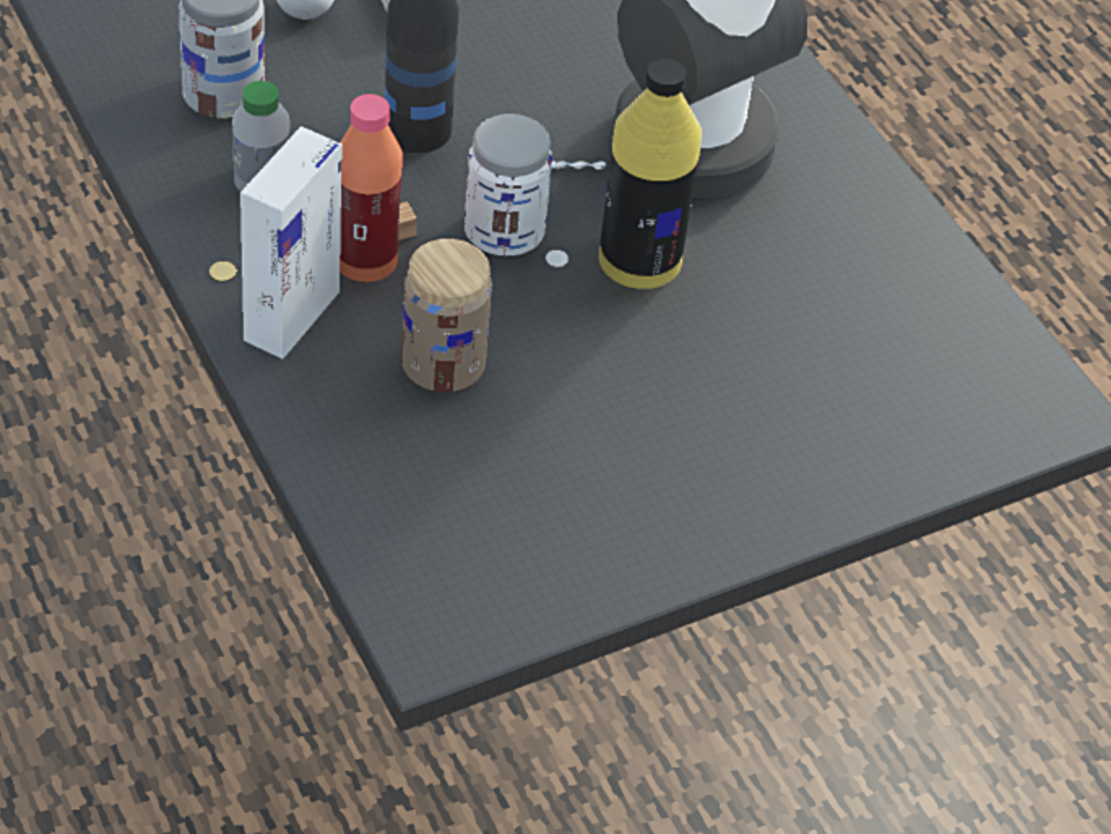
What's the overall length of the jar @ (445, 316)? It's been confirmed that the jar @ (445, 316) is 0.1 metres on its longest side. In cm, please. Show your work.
Actual size = 10.0 cm (your figure)
Answer: 10.0 cm
